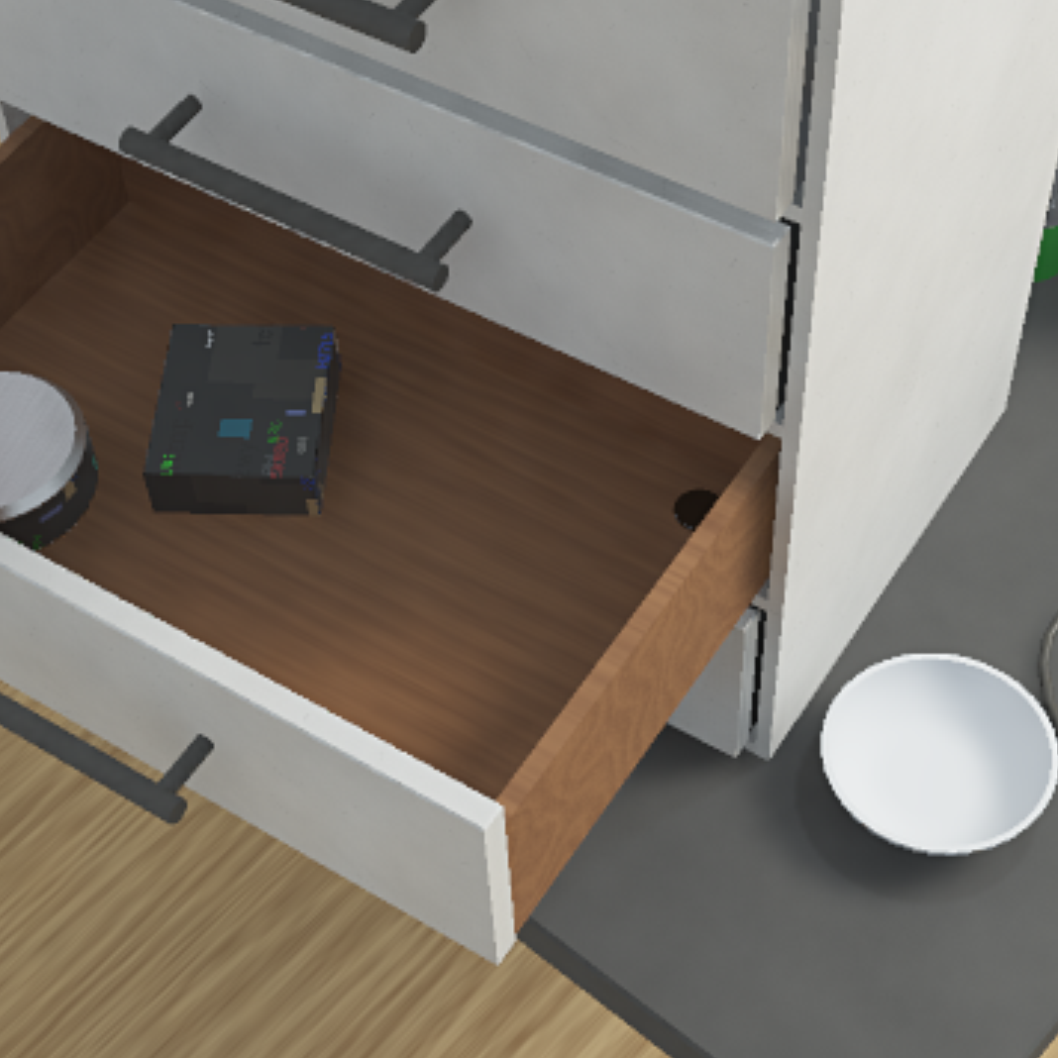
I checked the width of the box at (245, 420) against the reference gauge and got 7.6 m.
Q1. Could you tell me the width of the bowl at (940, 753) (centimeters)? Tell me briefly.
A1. Close to 10.2cm.

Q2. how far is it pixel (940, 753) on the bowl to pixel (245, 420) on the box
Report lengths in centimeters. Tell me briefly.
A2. Roughly 34.7cm.

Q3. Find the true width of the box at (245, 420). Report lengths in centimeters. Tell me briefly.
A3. It looks closer to 7.6cm, so I'd double-check that 7.6 m.

